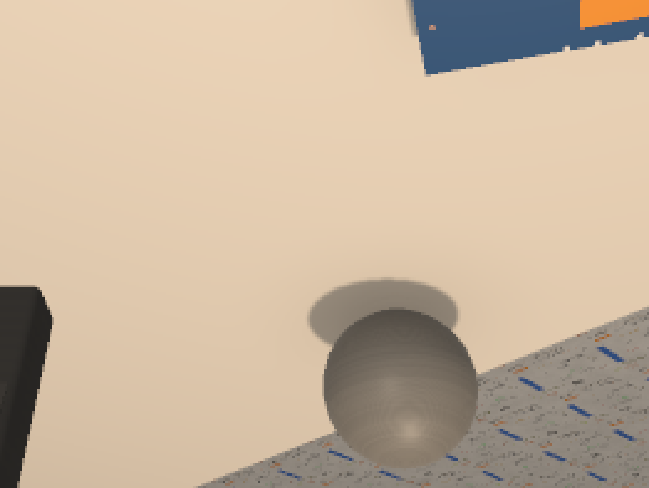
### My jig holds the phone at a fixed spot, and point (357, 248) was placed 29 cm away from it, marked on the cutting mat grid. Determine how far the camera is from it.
The distance between the lens and point (357, 248) is 29 cm.

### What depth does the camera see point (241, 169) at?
The scene depth at point (241, 169) is 25.4 cm.

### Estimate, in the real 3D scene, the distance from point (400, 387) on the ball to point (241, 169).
Point (400, 387) on the ball and point (241, 169) are 9.3 cm apart.

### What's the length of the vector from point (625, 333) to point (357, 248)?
From point (625, 333) to point (357, 248) it is 195.8 cm.

